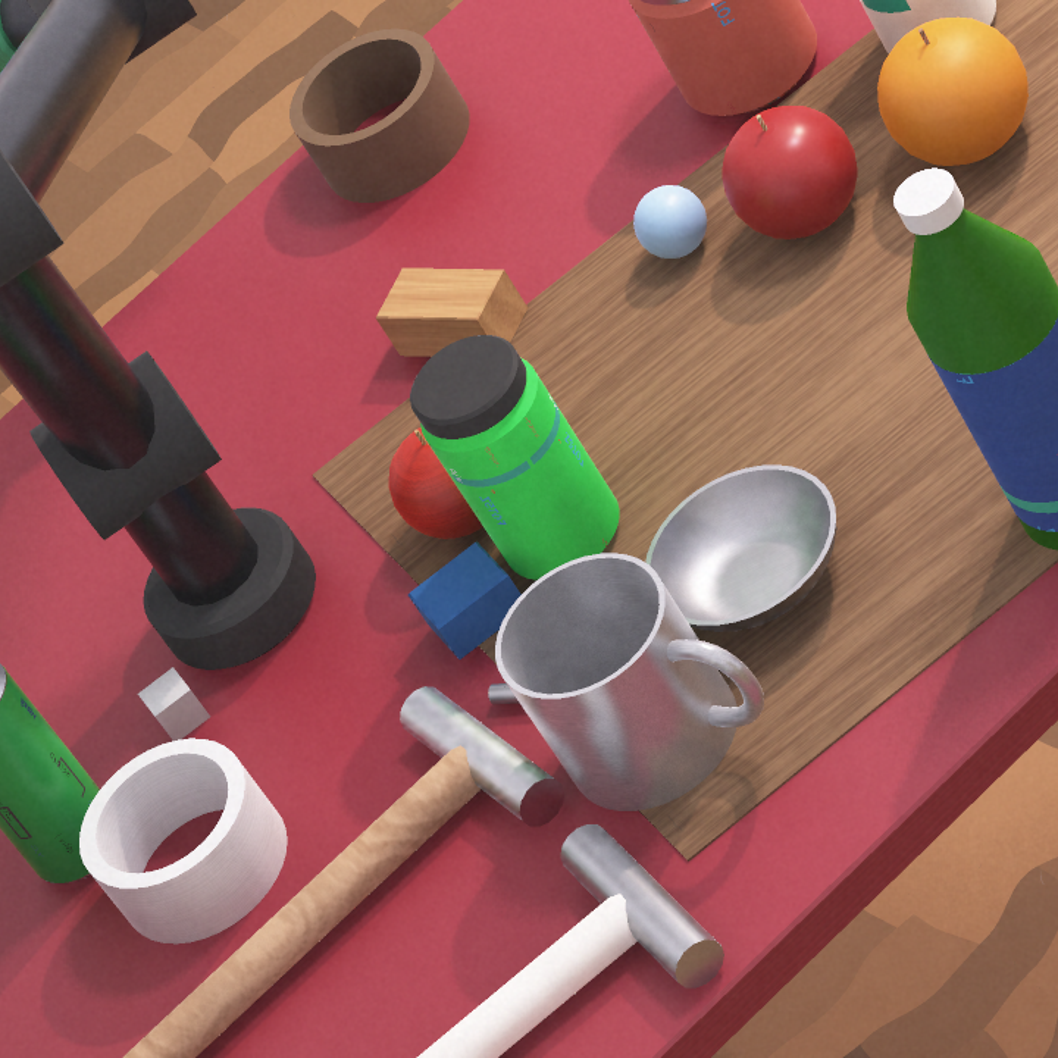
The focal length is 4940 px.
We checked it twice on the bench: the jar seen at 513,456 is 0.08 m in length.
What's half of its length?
0.04 m.
